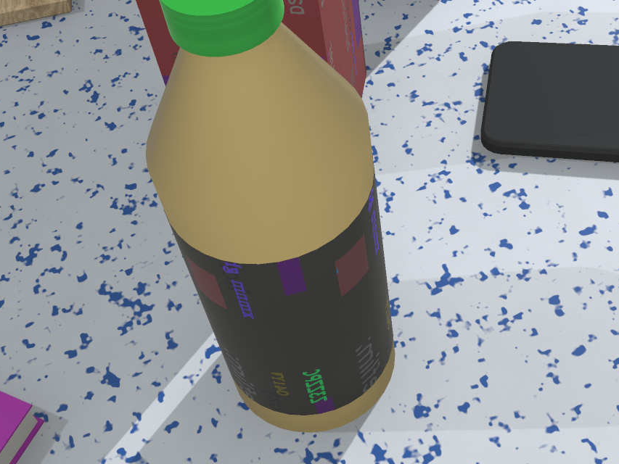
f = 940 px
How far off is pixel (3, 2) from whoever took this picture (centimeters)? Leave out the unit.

52.7

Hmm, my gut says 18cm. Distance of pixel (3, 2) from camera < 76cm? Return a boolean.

True

